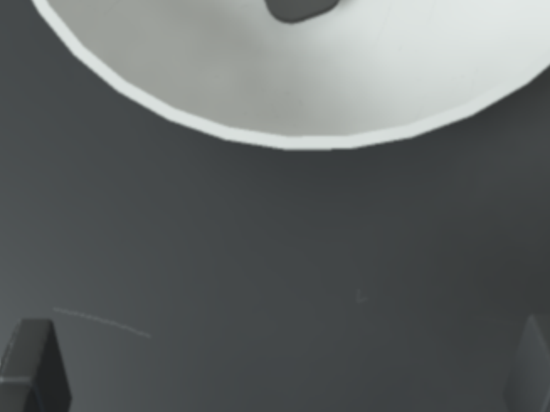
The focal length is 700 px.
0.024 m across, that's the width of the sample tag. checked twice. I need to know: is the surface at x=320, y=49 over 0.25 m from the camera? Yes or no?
No.
